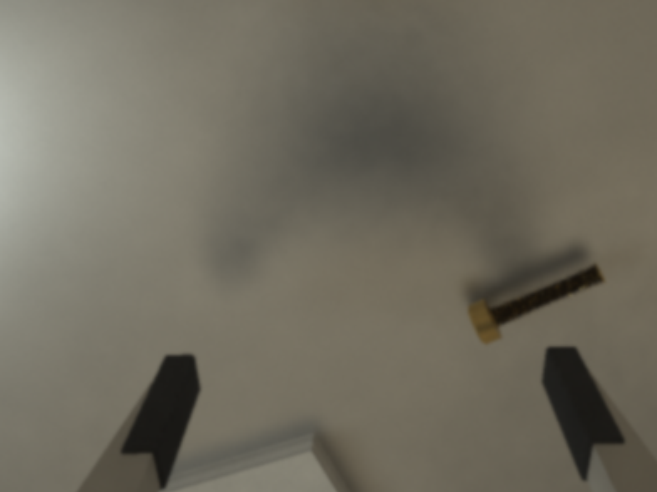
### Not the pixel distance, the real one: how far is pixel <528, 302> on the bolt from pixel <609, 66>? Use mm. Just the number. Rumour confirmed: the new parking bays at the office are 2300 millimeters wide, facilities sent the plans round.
62

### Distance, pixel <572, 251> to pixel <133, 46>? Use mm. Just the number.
121

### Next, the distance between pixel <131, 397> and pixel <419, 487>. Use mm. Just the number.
97

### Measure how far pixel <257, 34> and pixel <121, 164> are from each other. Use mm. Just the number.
49

